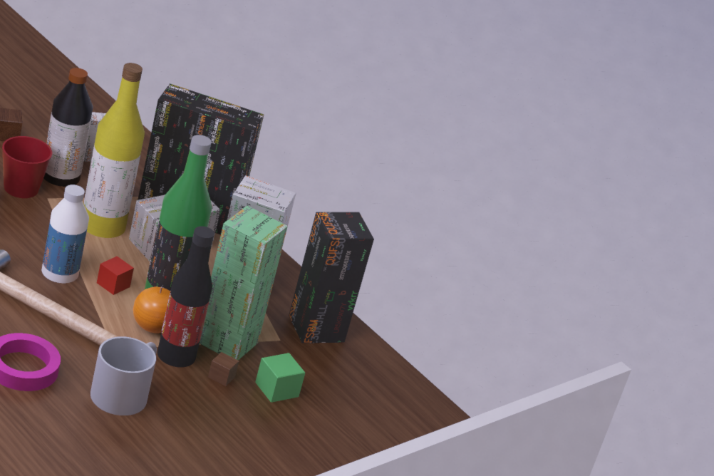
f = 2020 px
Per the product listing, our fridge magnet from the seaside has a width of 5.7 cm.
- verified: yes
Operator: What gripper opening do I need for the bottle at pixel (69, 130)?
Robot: 6 cm.
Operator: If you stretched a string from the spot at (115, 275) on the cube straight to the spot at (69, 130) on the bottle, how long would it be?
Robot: 31 cm.
